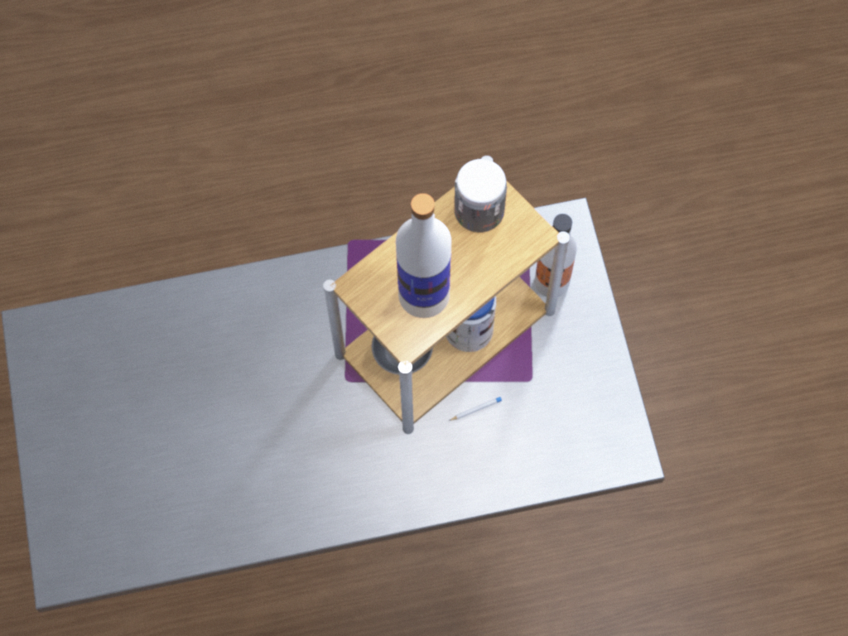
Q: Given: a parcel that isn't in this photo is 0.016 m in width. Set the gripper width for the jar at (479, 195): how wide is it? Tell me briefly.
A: The jar at (479, 195) measures 0.07 m across.
